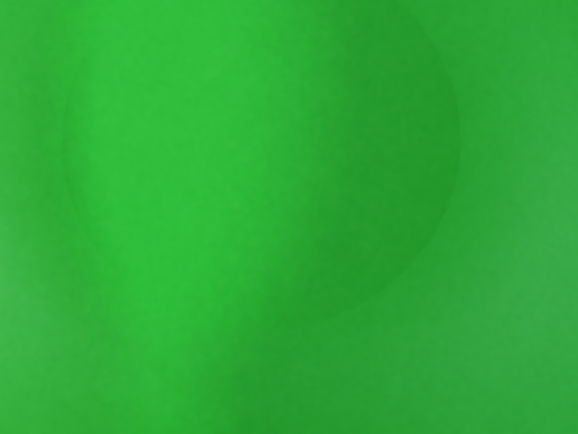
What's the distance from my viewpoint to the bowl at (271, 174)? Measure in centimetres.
21.2 cm

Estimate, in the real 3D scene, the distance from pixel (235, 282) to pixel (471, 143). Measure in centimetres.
5.1 cm

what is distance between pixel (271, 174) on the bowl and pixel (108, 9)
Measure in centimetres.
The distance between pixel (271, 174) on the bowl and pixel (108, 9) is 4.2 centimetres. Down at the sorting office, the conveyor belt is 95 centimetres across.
4.2 cm

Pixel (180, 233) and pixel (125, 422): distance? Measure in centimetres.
3.8 cm

